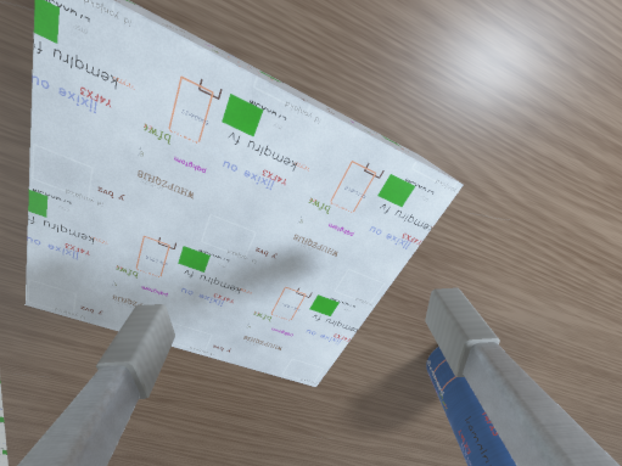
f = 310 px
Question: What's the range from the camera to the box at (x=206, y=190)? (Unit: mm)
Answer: 158 mm

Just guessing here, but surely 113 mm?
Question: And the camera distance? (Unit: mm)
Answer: 158 mm

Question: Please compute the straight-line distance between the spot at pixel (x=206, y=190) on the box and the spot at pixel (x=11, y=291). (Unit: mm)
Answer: 238 mm

